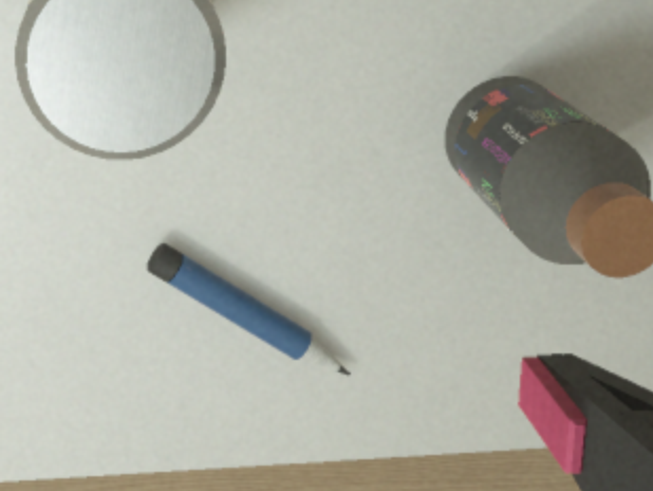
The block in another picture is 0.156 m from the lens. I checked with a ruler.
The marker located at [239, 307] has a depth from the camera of 0.481 m.
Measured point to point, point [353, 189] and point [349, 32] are 0.071 m apart.
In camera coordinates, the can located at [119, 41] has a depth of 0.317 m.
